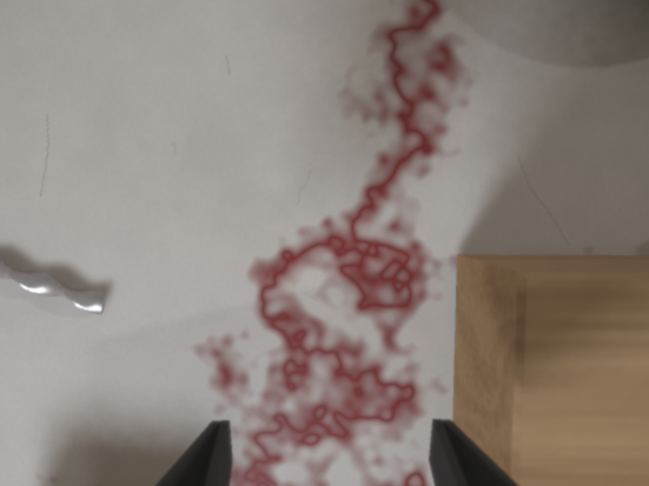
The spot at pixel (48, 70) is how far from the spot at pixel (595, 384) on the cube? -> They're about 0.162 m apart.
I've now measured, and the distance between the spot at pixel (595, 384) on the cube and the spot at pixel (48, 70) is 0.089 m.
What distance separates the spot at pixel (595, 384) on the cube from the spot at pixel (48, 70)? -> According to the information above, 0.089 m.
